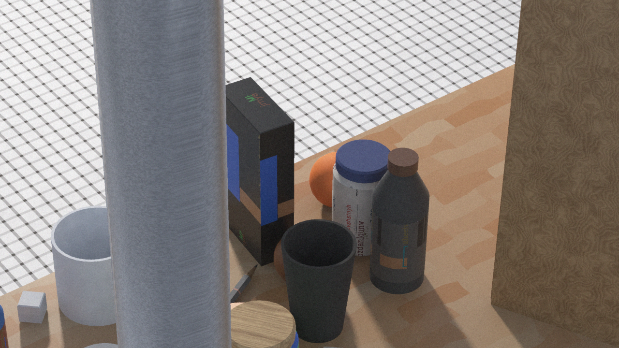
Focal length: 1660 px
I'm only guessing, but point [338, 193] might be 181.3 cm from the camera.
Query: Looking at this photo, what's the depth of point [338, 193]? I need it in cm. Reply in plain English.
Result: About 169.4 cm from the camera.
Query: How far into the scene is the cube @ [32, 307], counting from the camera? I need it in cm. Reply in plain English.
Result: The depth is 164 cm.
